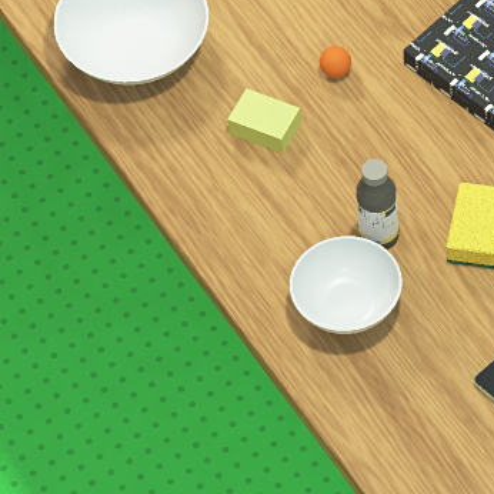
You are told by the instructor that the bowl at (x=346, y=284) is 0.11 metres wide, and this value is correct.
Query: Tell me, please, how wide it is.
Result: 0.11 metres wide.
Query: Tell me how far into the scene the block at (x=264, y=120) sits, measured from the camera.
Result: It's 4.1 metres away.
